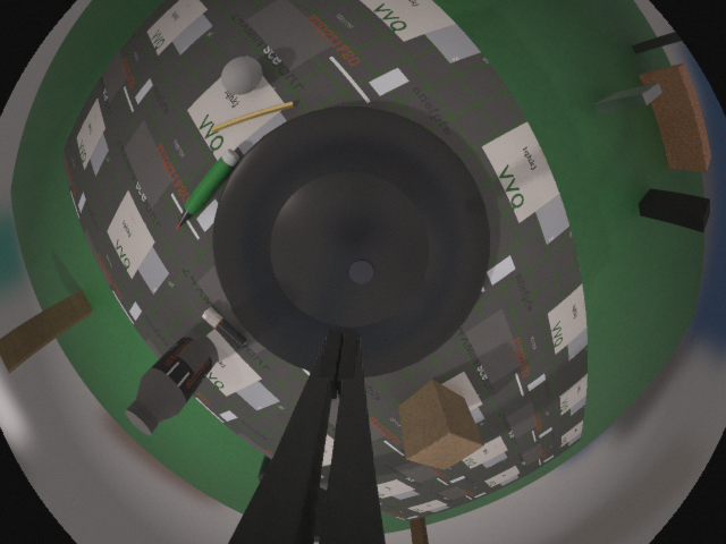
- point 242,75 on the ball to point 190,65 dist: 104 mm
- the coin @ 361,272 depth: 197 mm
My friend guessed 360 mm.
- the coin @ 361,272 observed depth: 197 mm
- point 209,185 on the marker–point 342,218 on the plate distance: 116 mm
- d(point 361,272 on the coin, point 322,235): 43 mm
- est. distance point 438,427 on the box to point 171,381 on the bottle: 241 mm
